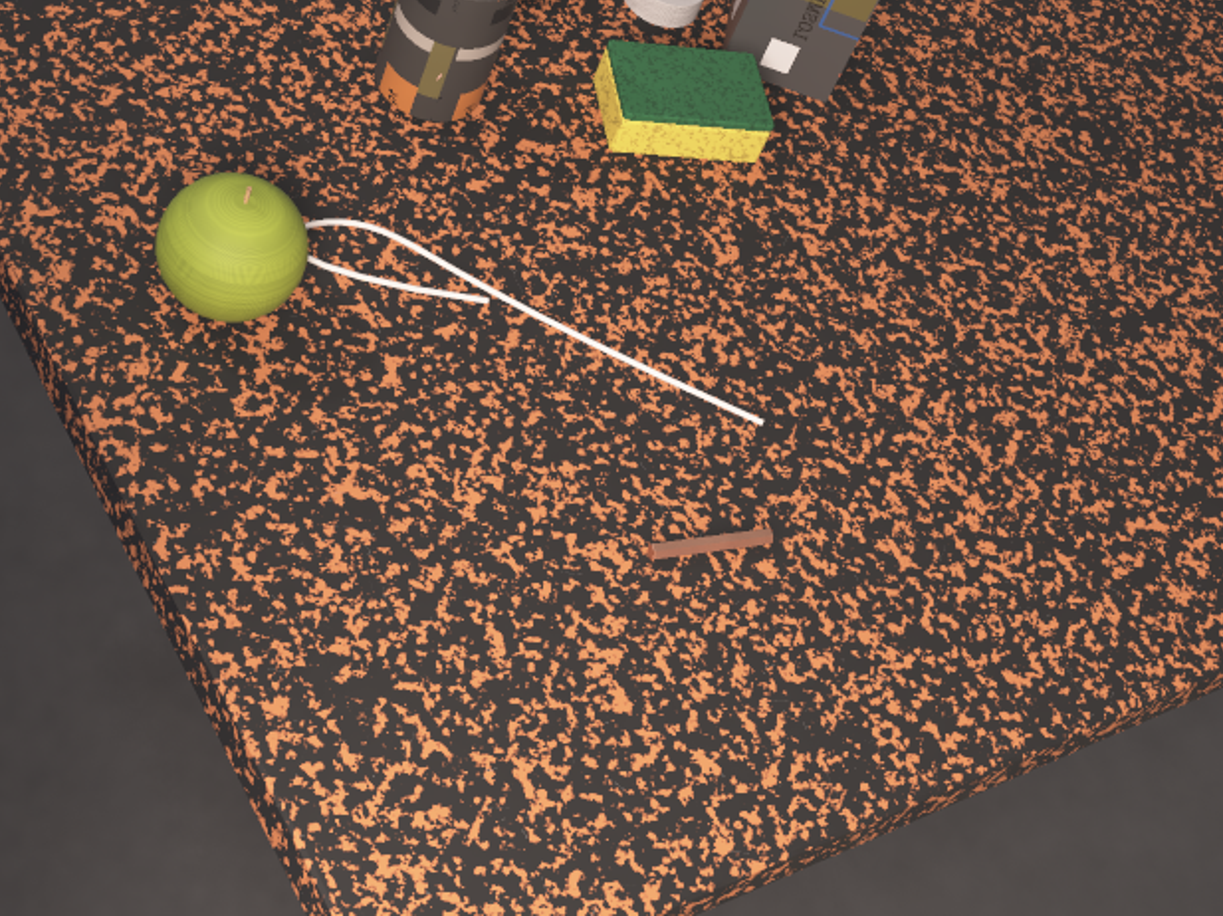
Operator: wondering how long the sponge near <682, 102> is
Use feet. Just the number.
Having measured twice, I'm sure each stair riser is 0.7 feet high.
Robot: 0.3
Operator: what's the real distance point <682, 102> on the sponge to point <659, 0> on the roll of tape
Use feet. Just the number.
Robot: 0.3
